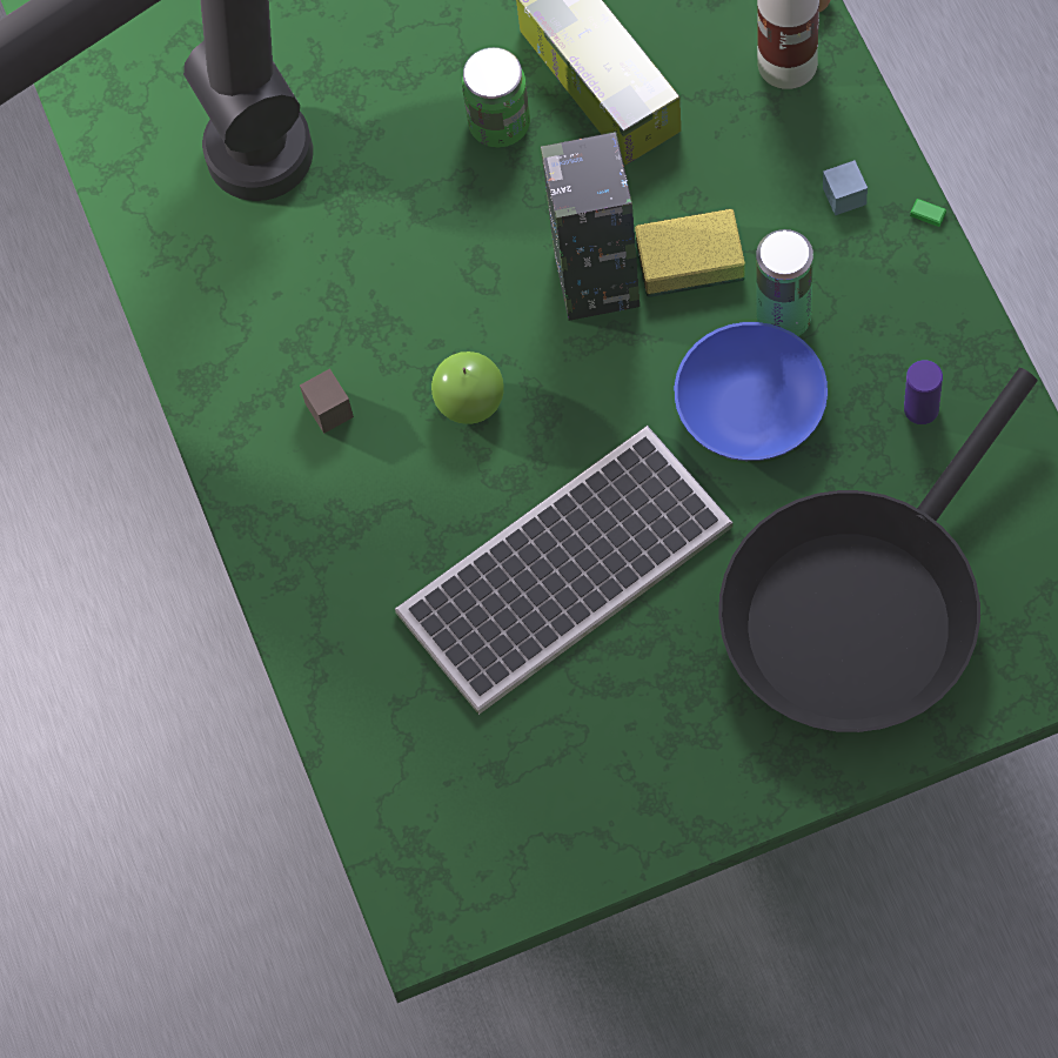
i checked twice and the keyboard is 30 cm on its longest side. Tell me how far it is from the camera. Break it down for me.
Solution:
Actual size ≈ 30.0 cm (your figure)
Endpoints: (436, 662), (689, 474)
Size in the image = √((689 − 436)² + (662 − 474)²) = 315 px
Focal length ≈ 3260 px
Distance = focal length × actual size ÷ size in the image = 3260 × 30.0 ÷ 315 = 310.5 cm
